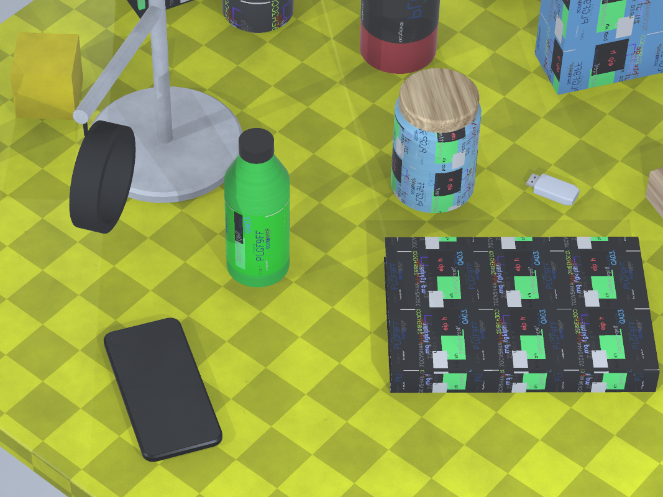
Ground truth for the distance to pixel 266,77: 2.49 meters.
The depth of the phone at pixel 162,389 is 2.16 meters.
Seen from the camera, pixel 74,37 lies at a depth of 2.43 meters.
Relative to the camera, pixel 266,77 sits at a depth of 2.49 meters.
